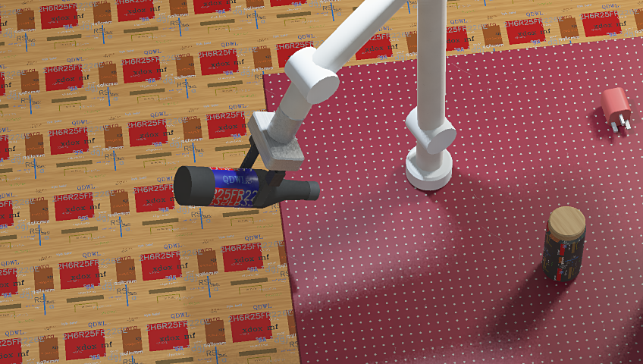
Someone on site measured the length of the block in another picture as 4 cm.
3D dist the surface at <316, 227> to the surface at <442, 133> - 26 cm
